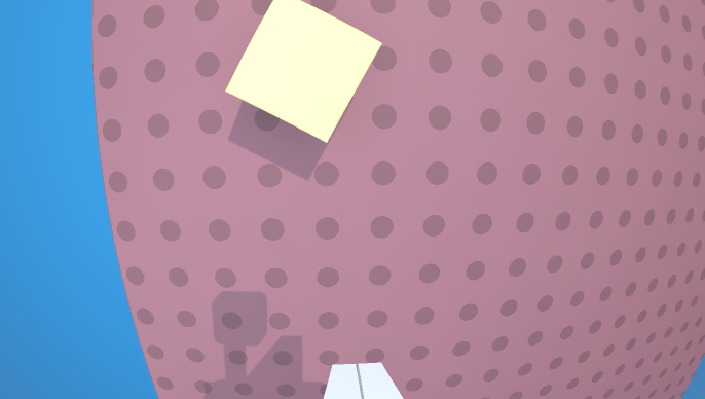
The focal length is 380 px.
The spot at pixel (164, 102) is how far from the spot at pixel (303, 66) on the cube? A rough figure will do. 11 cm
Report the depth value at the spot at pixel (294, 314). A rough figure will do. 27 cm
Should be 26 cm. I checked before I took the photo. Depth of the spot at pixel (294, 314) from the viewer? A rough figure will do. 26 cm
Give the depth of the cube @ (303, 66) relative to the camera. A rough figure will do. 16 cm
